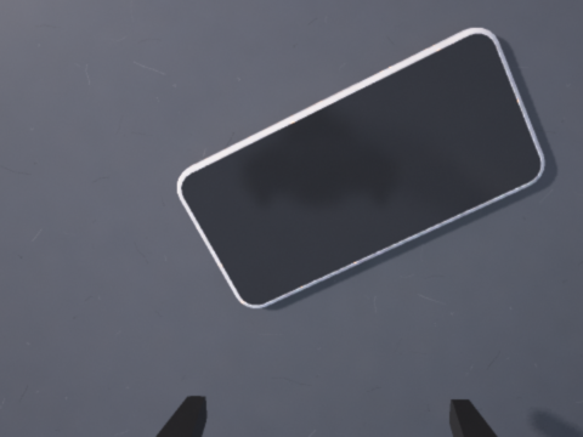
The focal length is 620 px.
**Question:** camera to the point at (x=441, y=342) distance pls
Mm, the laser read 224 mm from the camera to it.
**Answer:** 224 mm

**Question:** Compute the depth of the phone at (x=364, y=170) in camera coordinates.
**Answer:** around 201 mm

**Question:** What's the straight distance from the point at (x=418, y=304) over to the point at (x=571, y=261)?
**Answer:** around 55 mm

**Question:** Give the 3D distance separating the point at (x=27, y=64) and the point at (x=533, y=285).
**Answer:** around 185 mm

